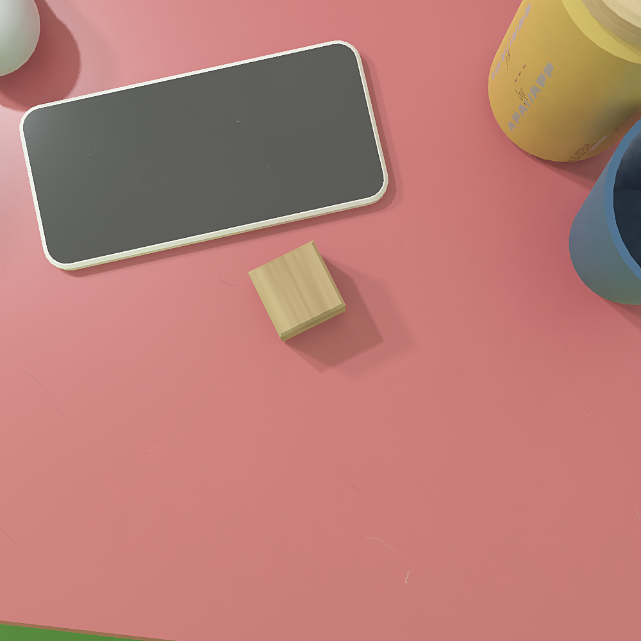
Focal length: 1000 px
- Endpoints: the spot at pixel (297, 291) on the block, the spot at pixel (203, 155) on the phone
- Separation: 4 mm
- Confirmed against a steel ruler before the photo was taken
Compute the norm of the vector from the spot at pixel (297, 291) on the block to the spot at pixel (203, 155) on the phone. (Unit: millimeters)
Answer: Roughly 76 mm. The 4 mm figure must have the wrong number or unit.
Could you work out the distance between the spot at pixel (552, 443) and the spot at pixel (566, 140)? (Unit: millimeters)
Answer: Around 127 mm, point to point.
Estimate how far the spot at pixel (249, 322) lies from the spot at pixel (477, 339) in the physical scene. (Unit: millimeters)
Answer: That's roughly 98 mm.
